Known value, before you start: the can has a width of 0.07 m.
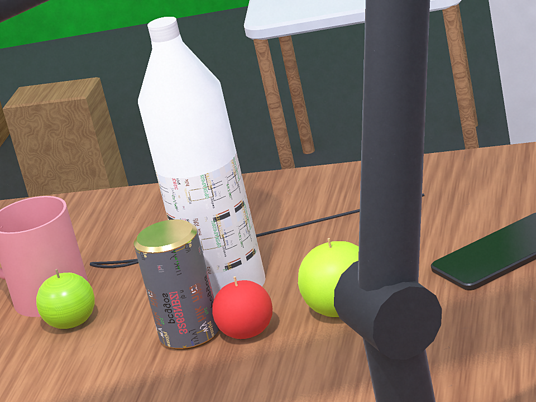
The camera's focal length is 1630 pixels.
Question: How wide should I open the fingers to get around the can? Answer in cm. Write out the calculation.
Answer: True size ≈ 7.0 cm (your figure)
No estimate is needed, so the answer is 7.0 cm.
